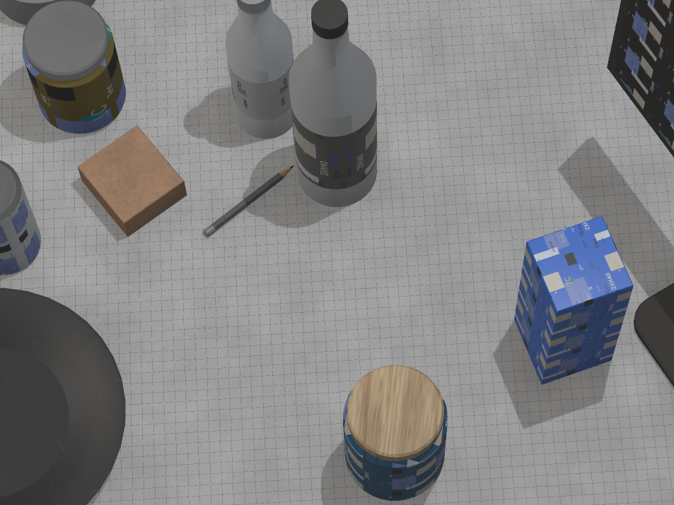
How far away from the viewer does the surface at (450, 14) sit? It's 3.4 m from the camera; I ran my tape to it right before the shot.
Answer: 3.4 m
